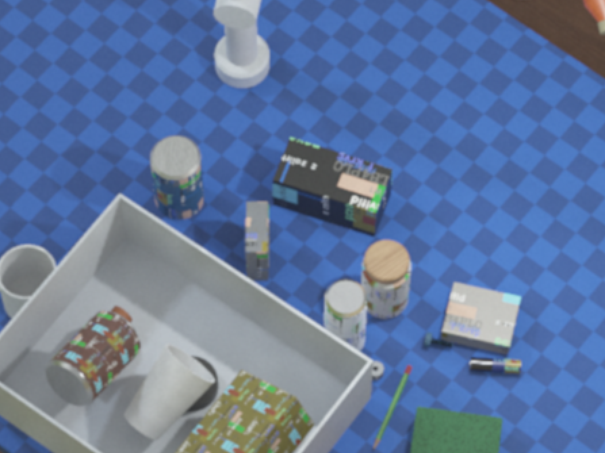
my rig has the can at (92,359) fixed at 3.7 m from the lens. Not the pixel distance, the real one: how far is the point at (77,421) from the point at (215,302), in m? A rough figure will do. about 0.3 m
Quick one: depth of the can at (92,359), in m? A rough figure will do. 3.7 m
